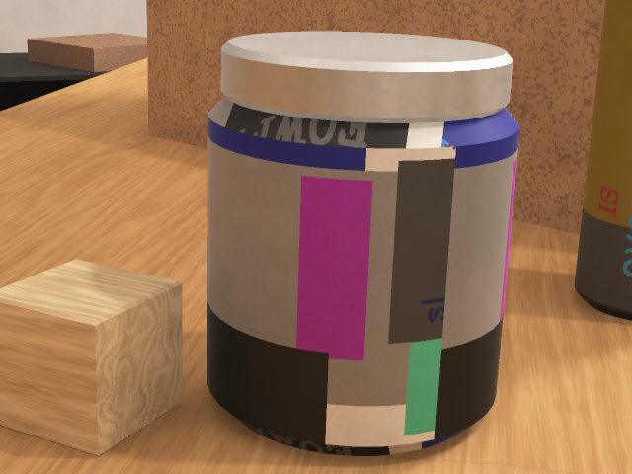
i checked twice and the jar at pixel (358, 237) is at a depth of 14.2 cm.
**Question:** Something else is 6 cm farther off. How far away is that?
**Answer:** 20.2 cm

